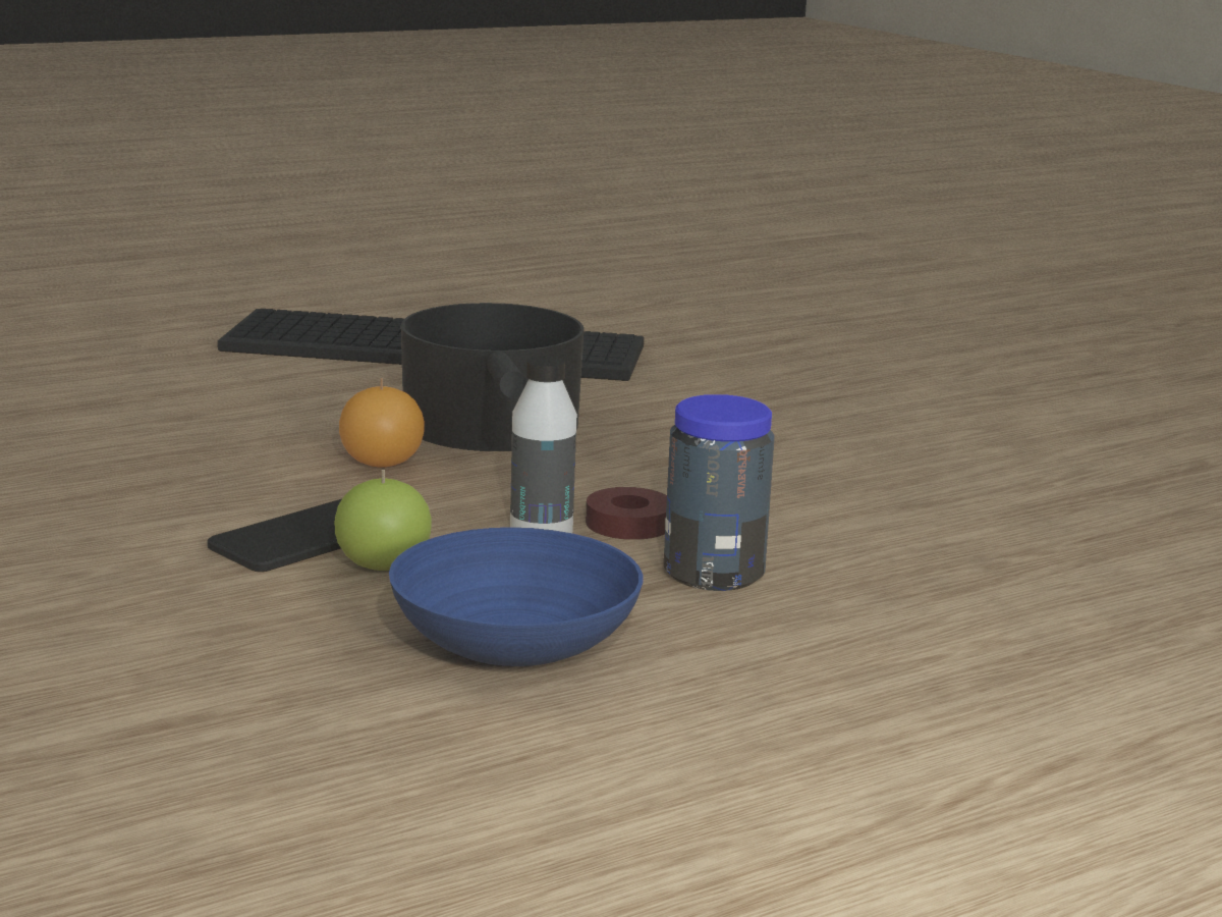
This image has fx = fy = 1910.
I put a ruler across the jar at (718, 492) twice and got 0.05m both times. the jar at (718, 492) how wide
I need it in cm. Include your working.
Real size ≈ 5.0 cm (your figure)
Answer: 5.0 cm
